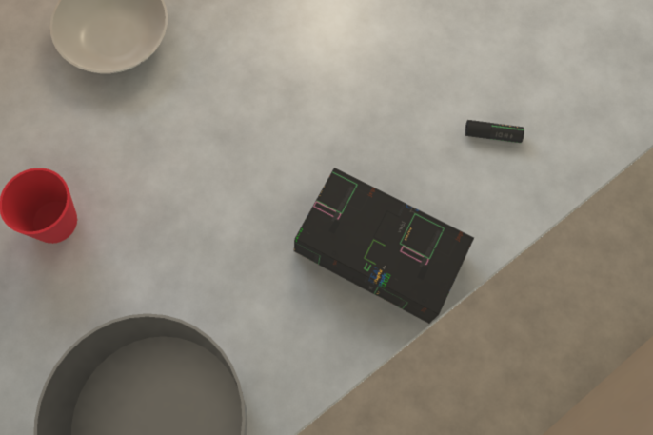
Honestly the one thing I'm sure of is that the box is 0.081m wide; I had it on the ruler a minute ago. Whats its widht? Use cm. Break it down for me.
Real size = 8.1 cm (as stated)
Answer: 8.1 cm
